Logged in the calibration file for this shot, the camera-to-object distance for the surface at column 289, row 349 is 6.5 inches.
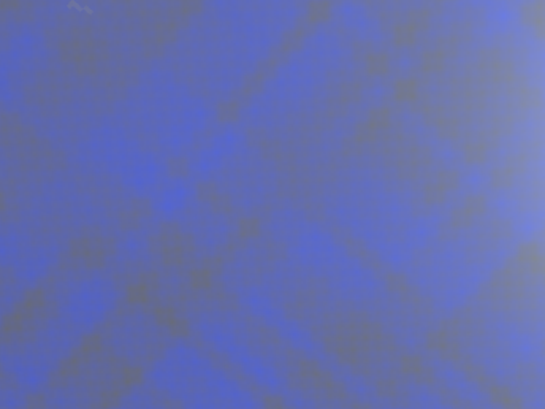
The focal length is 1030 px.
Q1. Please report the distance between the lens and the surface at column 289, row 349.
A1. 6.5 inches

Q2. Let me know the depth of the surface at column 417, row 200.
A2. 6.2 inches

